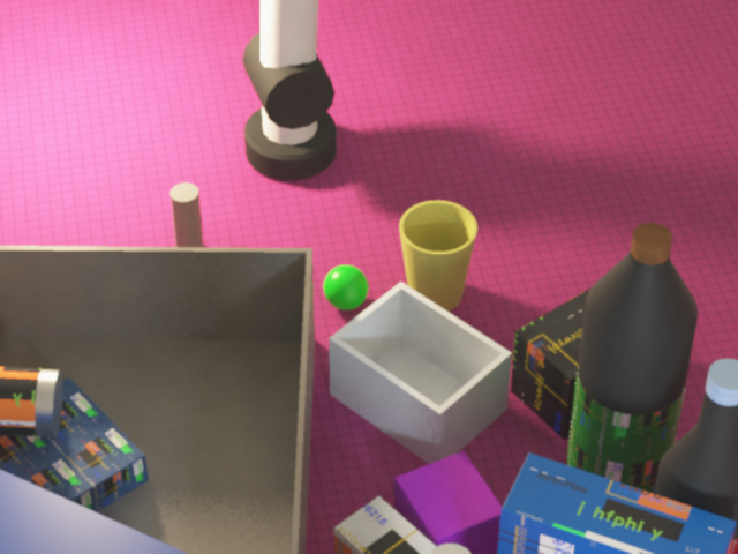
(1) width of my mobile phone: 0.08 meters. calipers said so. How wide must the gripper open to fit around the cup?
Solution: 0.07 meters.
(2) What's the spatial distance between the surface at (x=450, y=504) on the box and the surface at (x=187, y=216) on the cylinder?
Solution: 0.42 meters.
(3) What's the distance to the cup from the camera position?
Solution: 1.78 meters.
